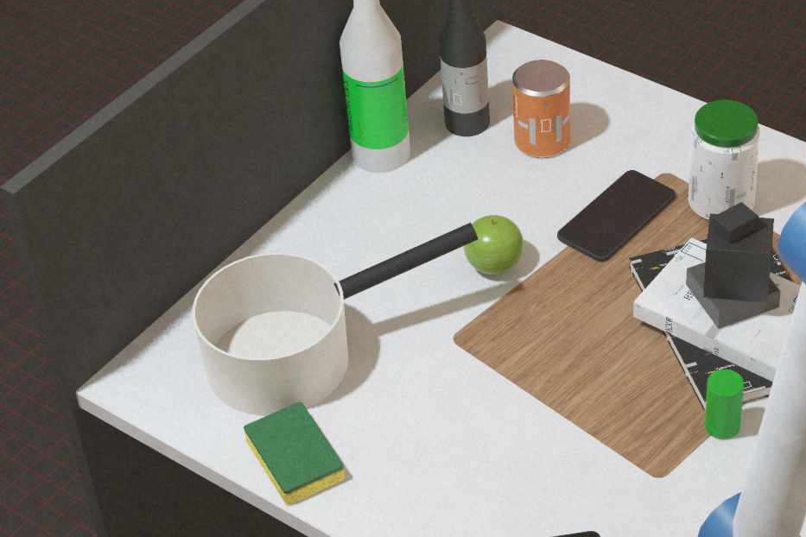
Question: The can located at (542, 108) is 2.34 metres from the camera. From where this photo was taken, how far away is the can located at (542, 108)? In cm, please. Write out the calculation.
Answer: Distance = 234.0 cm (given)
No estimate is needed, so the answer is 234.0 cm.
